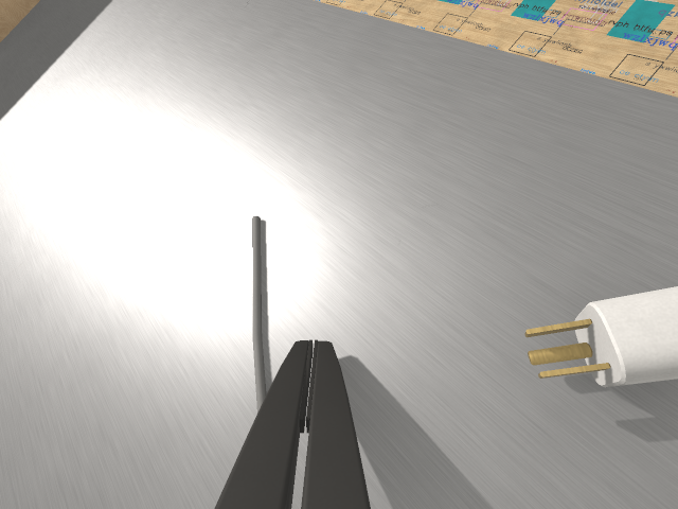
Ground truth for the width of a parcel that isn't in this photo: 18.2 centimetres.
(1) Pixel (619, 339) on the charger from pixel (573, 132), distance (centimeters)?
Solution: 10.2 centimetres.
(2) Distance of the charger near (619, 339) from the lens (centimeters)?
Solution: 9.3 centimetres.
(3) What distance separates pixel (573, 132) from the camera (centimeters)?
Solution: 15.6 centimetres.
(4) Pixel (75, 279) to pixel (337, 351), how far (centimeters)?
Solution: 20.9 centimetres.
